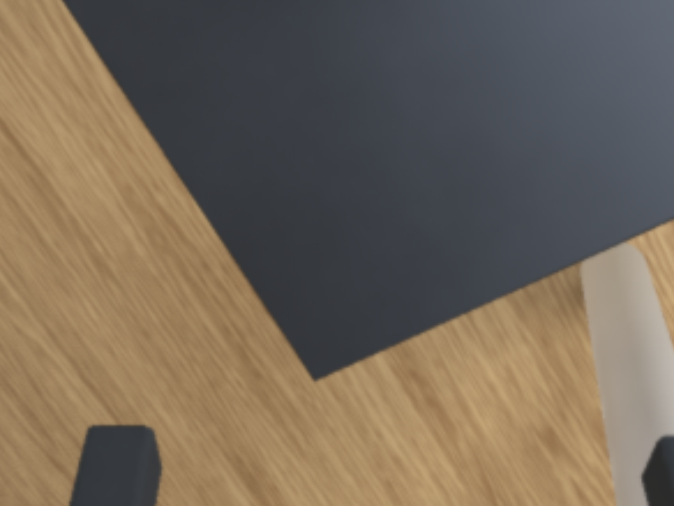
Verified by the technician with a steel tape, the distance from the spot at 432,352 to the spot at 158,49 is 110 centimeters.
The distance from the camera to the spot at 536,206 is 39 centimeters.
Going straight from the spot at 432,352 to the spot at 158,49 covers 110 centimeters.
